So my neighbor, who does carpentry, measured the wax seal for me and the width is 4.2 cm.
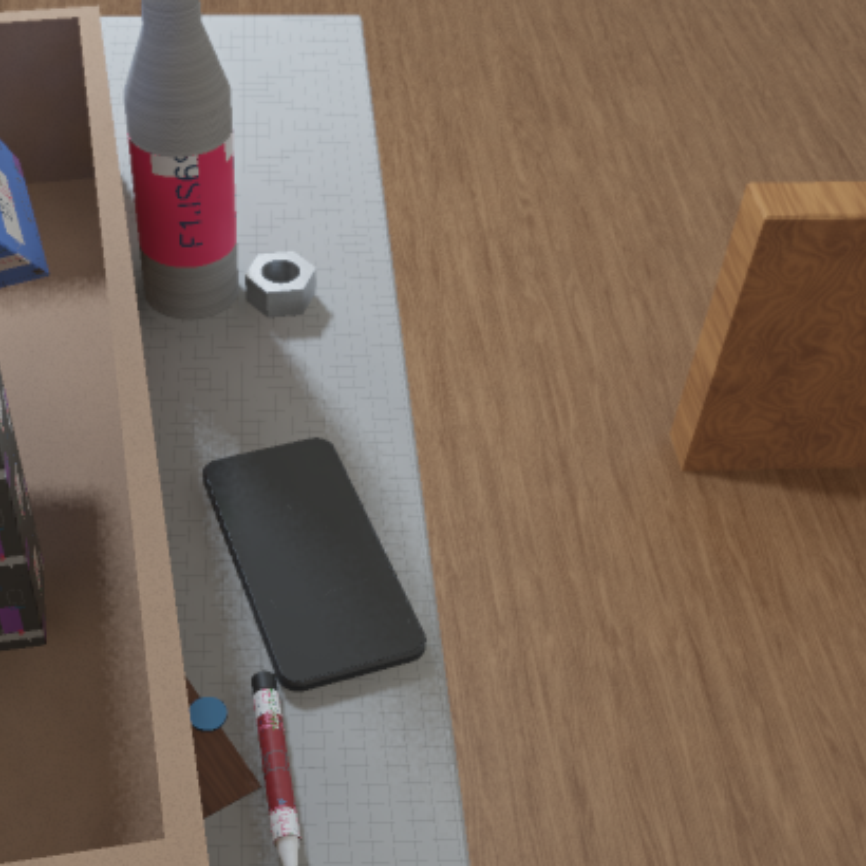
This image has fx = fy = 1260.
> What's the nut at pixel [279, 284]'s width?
~4.2 cm
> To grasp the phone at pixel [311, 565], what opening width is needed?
~7.5 cm
